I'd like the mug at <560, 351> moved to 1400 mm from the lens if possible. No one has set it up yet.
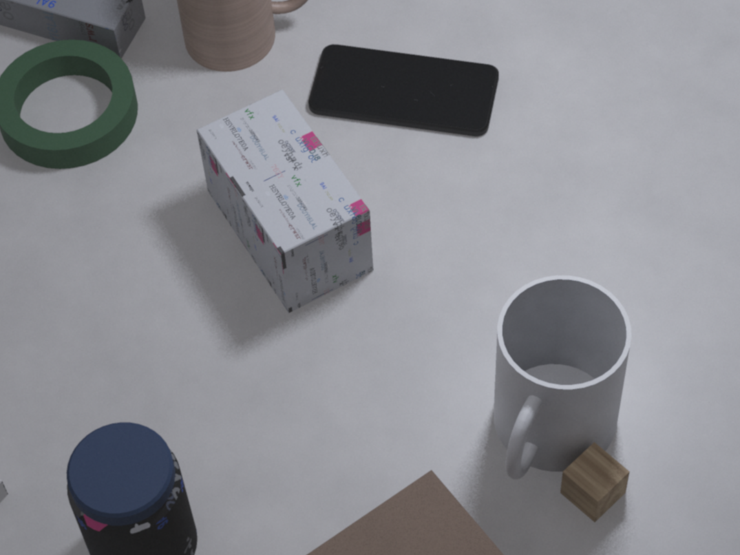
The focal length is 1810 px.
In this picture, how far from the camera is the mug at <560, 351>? It's roughly 1254 mm from the lens.
